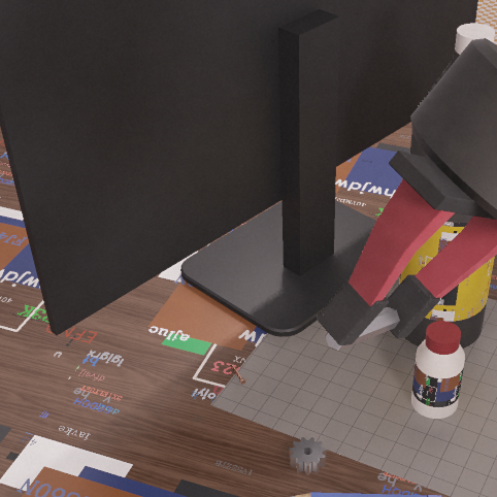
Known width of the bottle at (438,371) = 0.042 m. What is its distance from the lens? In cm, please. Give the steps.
Actual span = 4.2 cm (from the question)
Edges: (414, 366), (462, 373)
Span in pixels = √((462 − 414)² + (373 − 366)²) = 49 px
Focal length ≈ 900 px
Distance = focal length × actual span ÷ span in pixels = 900 × 4.2 ÷ 49 = 77.1 cm
